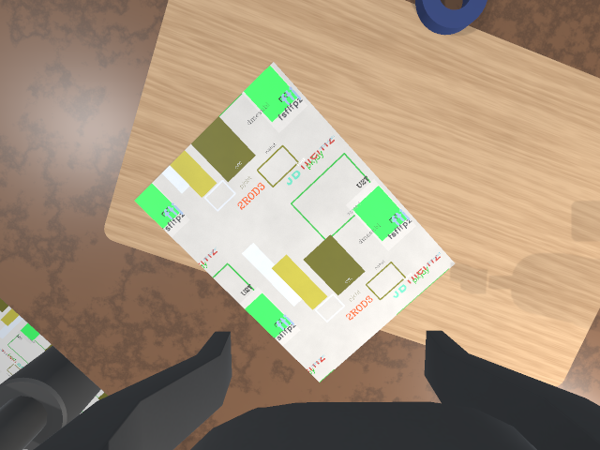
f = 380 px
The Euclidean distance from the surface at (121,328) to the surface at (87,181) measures 6.7 in.
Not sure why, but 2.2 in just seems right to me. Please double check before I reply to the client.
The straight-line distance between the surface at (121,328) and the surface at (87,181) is 6.7 in.
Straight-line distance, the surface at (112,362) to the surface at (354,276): 11.7 in.
